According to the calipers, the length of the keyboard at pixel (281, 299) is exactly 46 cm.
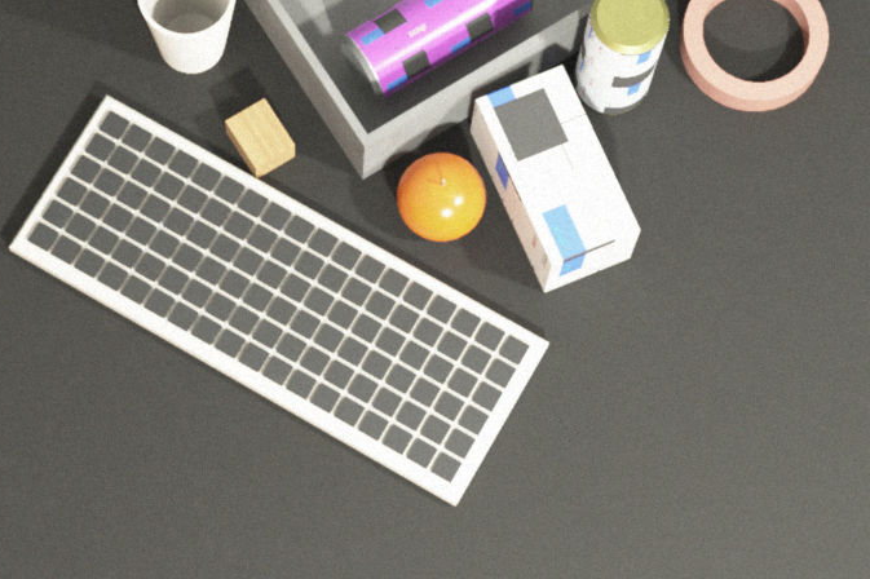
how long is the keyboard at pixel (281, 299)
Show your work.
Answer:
Physical size = 46.0 cm (given)
There's nothing to calculate: the length is 46.0 cm.
